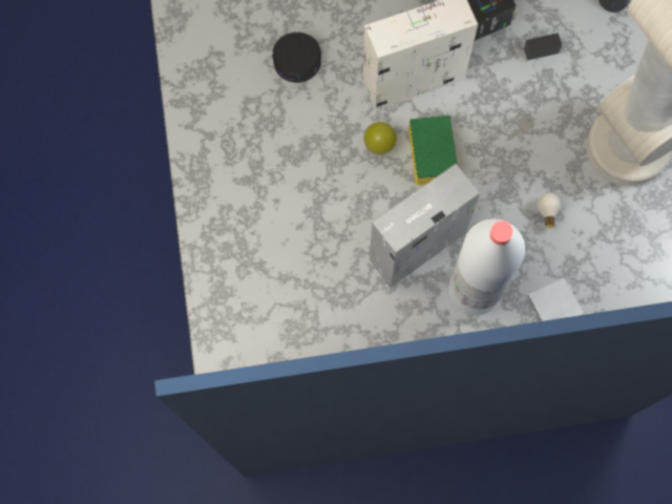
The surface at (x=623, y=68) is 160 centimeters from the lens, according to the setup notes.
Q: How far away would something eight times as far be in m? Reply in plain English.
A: It works out to 12.8 metres.
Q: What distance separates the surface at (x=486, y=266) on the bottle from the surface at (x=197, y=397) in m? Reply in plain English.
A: Straight line: 0.38 metres.
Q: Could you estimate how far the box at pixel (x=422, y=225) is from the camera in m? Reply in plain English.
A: That's 1.35 metres.
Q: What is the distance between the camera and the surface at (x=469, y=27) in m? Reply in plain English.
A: 1.44 metres from the camera.
